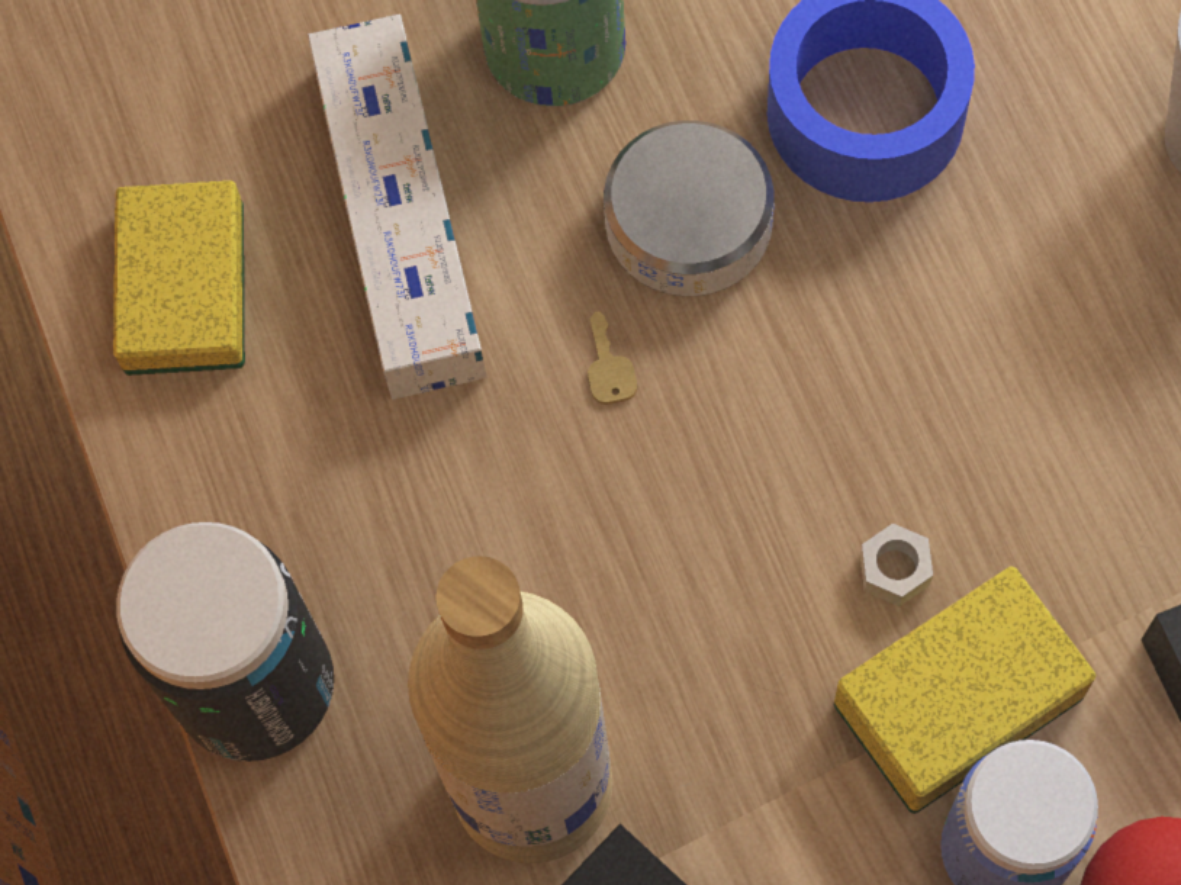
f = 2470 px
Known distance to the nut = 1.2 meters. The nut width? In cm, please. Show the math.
Depth ≈ 120.0 cm (your figure)
Opposite edges: (861, 550), (931, 579)
Apparent size = √((931 − 861)² + (579 − 550)²) = 76 px
Physical size = depth × apparent size / focal length = 120.0 × 76 / 2470 = 3.7 cm
